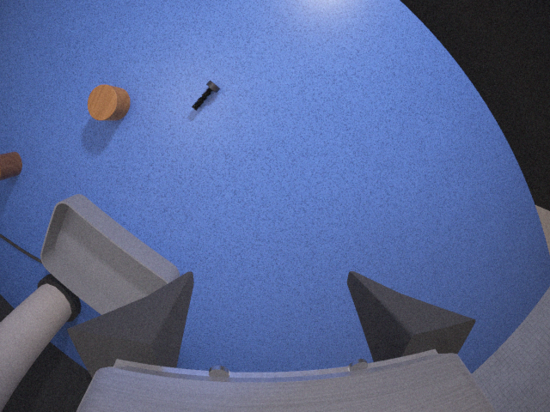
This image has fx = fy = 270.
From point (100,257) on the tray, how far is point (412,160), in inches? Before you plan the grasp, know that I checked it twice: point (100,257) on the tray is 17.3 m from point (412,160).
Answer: I think there's been a mix-up: it looks like 17.3 in, not 17.3 m.
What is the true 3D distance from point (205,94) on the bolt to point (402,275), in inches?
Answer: ~13.8 in.
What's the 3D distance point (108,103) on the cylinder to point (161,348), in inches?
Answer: ~10.8 in.
